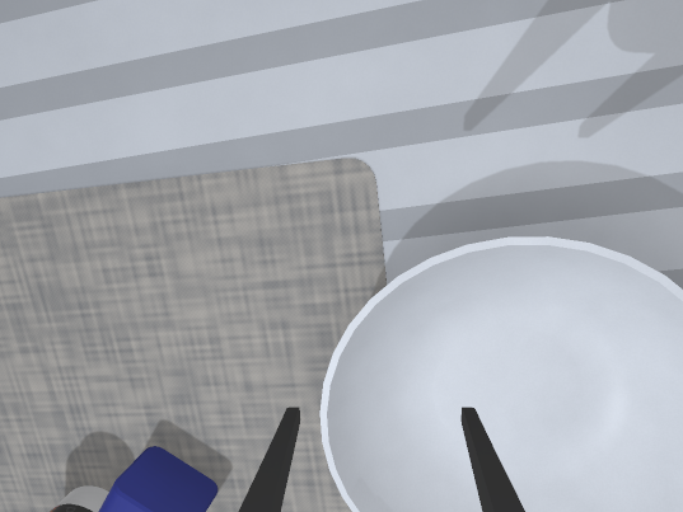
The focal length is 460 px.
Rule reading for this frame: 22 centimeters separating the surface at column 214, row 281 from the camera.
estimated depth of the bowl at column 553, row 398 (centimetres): 19.6
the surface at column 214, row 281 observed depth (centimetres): 22
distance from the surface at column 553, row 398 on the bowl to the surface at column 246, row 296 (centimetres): 14.6
